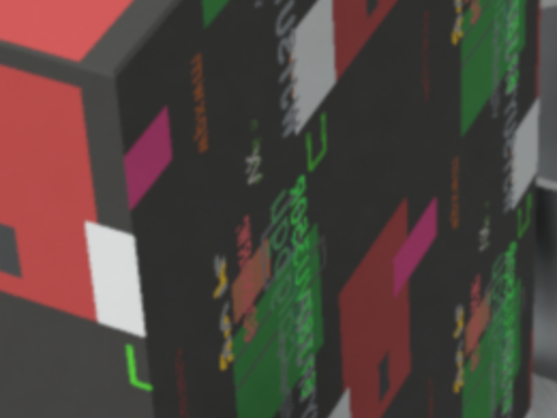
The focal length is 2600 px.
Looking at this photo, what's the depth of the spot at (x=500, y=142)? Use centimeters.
66 centimetres

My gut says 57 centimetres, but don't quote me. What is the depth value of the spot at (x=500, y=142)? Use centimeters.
66 centimetres

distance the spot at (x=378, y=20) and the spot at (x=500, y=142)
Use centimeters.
11 centimetres

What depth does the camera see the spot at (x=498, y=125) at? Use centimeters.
65 centimetres

